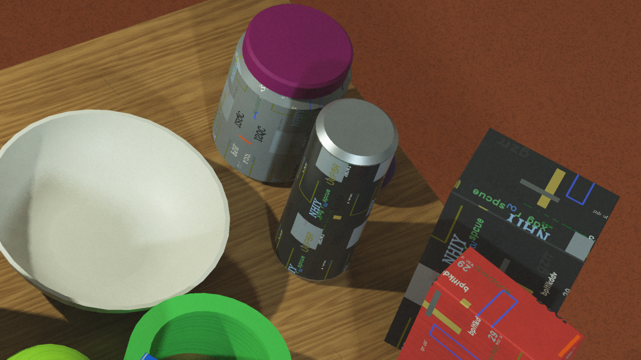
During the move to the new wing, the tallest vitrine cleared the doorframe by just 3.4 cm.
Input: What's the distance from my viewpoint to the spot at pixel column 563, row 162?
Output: ~269 cm
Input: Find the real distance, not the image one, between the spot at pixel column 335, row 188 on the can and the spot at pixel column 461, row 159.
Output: ~118 cm
